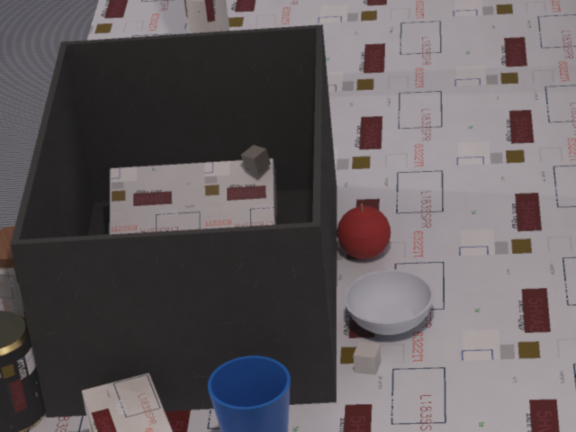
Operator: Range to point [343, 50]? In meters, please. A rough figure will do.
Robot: 2.5 m
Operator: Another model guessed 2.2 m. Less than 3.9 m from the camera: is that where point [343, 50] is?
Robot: yes
